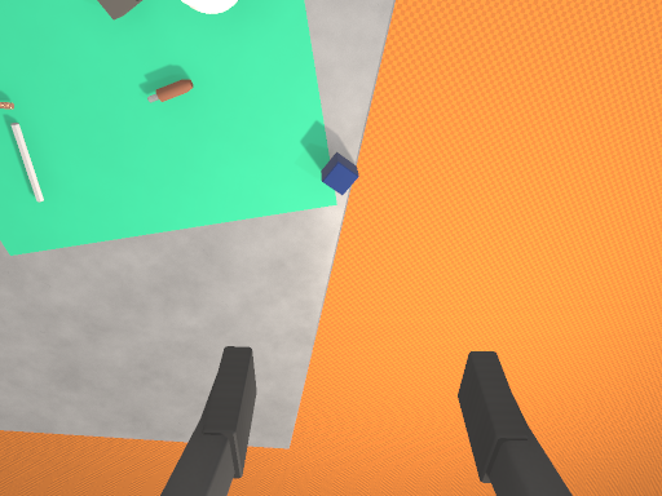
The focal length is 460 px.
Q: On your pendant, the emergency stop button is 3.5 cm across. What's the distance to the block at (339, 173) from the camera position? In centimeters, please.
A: It's roughly 44.8 centimeters from the lens.
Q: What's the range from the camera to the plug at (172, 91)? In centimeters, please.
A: I'd estimate 41.2 centimeters.
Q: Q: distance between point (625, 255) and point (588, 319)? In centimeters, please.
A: They're about 25.5 centimeters apart.
